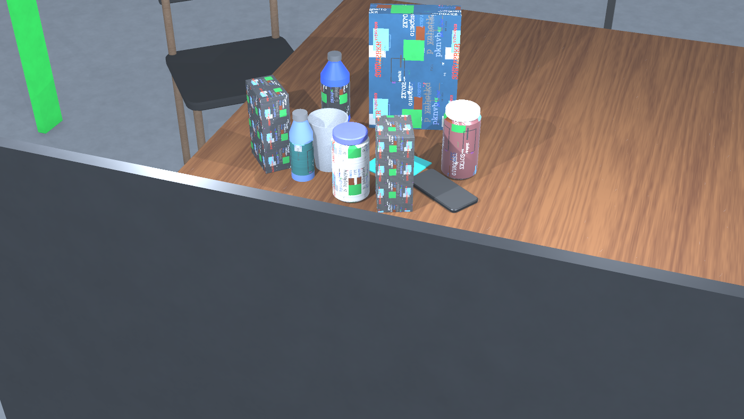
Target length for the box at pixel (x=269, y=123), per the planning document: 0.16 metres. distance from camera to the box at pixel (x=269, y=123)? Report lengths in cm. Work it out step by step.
Physical size ≈ 19.6 cm
Opposite edges: (265, 76), (274, 171)
Size in pixels = sqrt((274 - 265)^2 + (171 - 76)^2) = 95 px
Focal length ≈ 920 px
Distance = focal length * physical size / size in pixels = 920 * 19.6 / 95 = 189.8 cm
